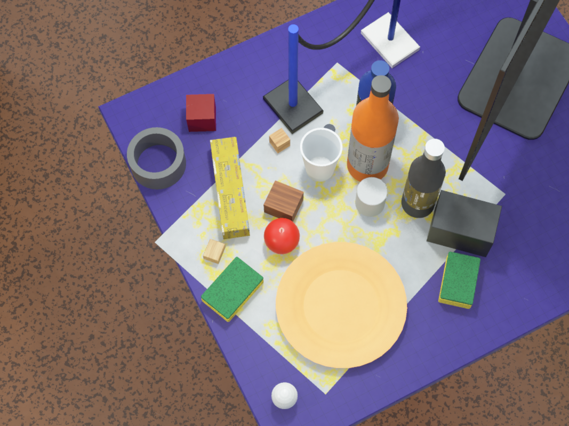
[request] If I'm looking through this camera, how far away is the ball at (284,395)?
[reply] around 1.67 metres
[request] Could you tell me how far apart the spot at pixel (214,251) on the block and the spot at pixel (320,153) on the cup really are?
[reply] around 0.27 metres
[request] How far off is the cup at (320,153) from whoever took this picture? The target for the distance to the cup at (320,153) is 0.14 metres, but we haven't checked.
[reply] around 1.86 metres
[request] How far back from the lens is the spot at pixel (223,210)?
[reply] around 1.79 metres
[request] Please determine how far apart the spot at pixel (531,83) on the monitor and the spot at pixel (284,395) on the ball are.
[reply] around 0.75 metres
